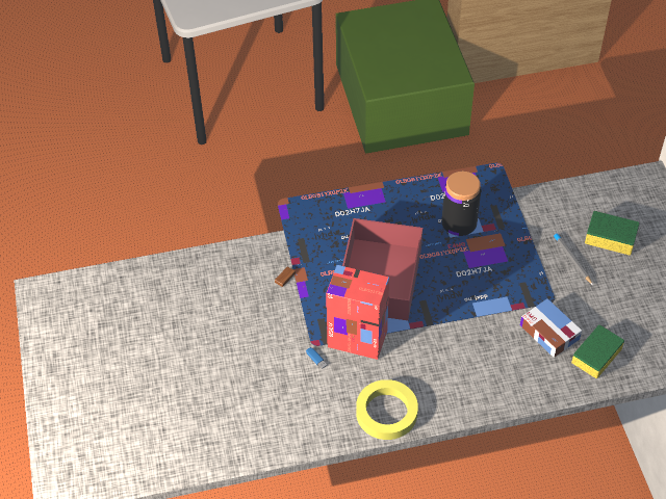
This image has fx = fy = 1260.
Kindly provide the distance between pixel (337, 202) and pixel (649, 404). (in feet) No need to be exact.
3

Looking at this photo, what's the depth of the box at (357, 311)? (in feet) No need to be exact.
7

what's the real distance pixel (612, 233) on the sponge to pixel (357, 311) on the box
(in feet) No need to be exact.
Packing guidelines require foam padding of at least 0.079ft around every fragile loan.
2

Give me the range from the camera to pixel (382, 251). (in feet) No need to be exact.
8

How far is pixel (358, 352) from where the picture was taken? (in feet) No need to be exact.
8

